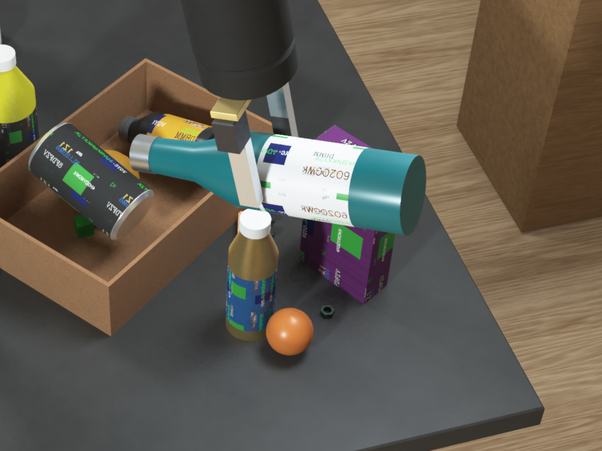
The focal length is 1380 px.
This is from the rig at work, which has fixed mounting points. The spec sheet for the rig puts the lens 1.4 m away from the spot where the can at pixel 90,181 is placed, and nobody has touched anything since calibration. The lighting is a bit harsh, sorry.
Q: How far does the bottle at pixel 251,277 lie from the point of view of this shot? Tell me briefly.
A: 1.34 m.
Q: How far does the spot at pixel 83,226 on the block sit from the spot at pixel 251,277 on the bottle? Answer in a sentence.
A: I get 0.24 m.
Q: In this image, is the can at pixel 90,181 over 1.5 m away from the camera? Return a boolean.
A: false
